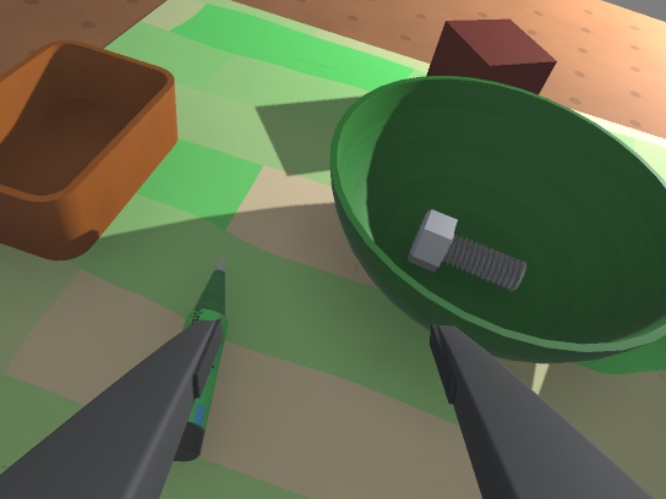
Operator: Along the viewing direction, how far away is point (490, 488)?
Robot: 3.4 inches
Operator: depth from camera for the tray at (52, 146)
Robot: 10.5 inches
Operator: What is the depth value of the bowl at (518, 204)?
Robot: 11.4 inches
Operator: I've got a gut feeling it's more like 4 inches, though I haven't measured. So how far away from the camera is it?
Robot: 11.4 inches
